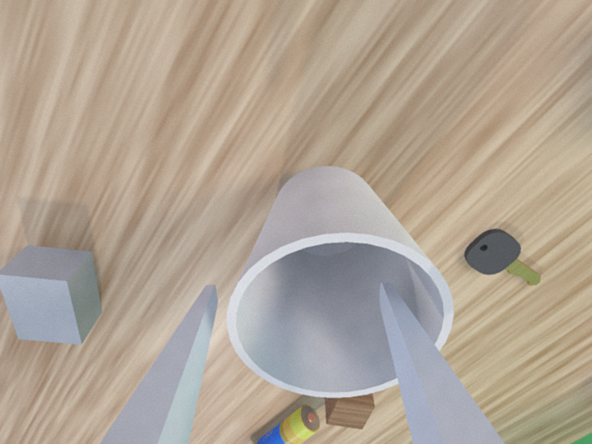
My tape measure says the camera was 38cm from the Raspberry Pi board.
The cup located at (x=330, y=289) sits 17.9cm from the camera.
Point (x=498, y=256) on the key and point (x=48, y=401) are 30.9cm apart.
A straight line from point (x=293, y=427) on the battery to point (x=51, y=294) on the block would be 17.3cm long.
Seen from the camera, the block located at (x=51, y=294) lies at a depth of 18.4cm.
